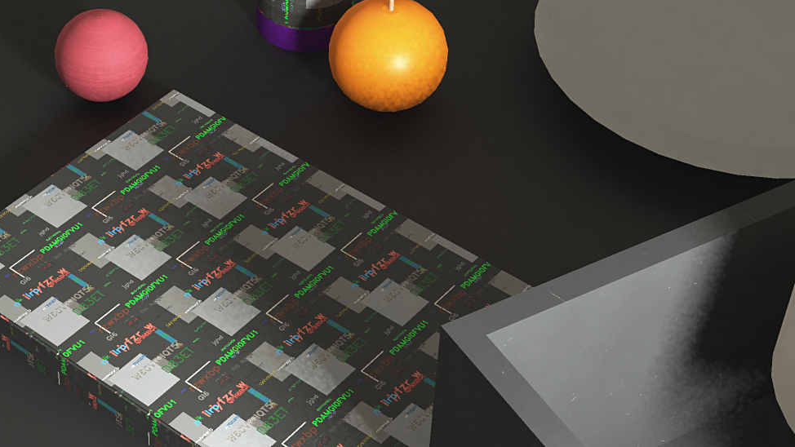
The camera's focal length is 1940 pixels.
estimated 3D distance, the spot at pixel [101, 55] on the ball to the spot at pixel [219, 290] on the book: 6 inches
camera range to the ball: 38 inches
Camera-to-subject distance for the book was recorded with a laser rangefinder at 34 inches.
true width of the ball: 2 inches
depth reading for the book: 34 inches
